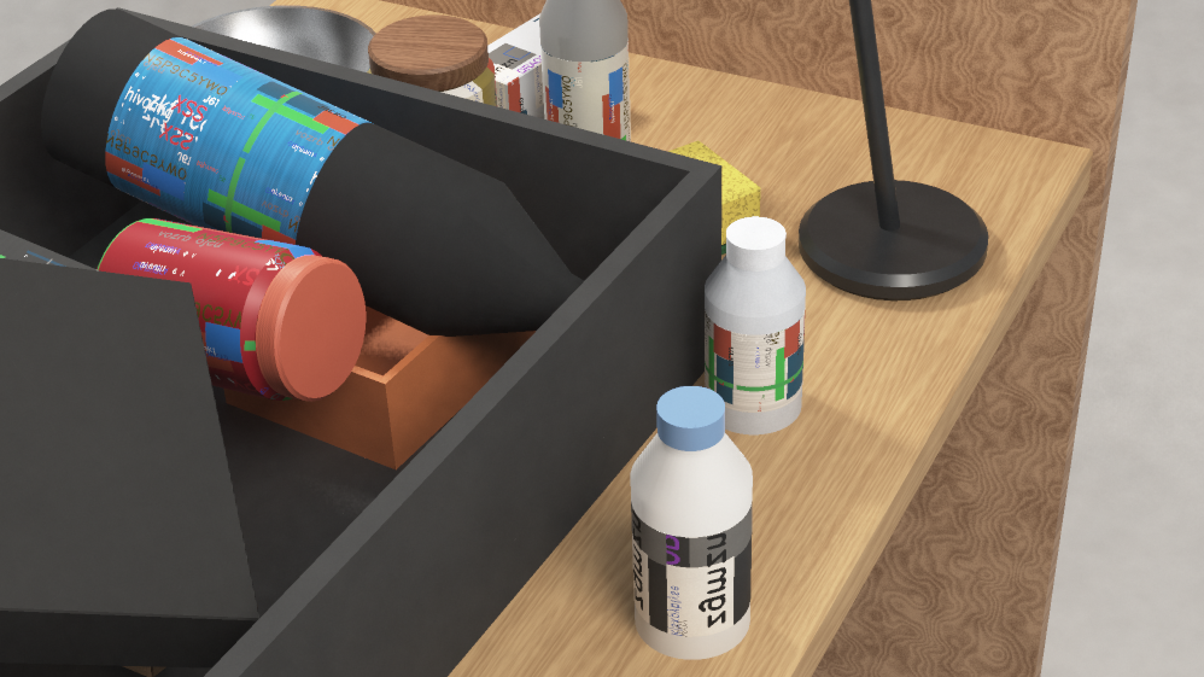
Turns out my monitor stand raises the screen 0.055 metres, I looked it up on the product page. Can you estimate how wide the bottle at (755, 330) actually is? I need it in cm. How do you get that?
Distance: about 107.2 cm
Opposite edges: (705, 325), (804, 325)
Size in pixels = 804 - 705 = 99 px
Focal length: about 2100 px
Physical size = distance * size in pixels / focal length = 107.2 * 99 / 2100 = 5.1 cm
